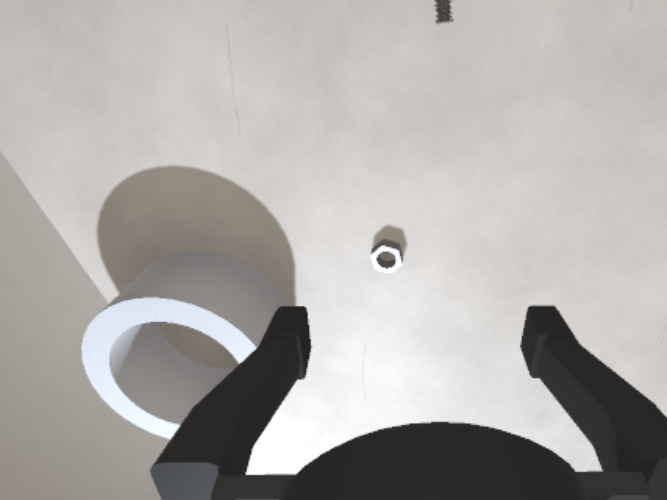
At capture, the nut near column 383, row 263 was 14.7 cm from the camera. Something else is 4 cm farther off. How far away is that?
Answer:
Going by the figure you gave, it's 18.7 cm.
